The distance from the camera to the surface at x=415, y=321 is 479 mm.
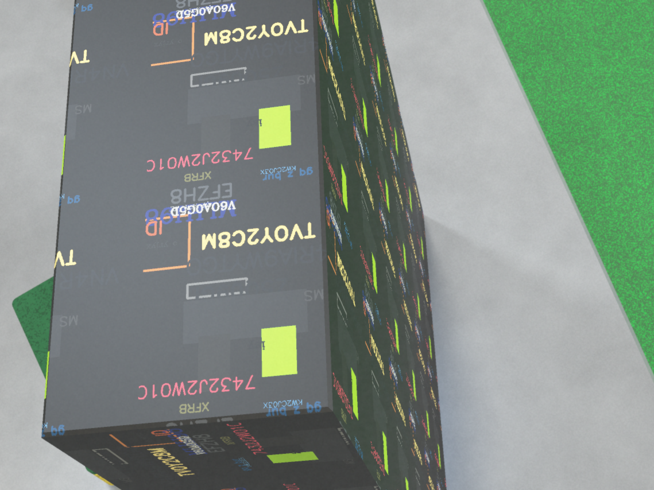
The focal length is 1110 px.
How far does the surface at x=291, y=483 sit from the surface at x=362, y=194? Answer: Around 91 mm.
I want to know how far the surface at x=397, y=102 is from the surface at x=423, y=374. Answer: Around 127 mm.
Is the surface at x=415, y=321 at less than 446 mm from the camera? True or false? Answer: False.
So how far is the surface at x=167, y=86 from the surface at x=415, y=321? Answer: Around 234 mm.
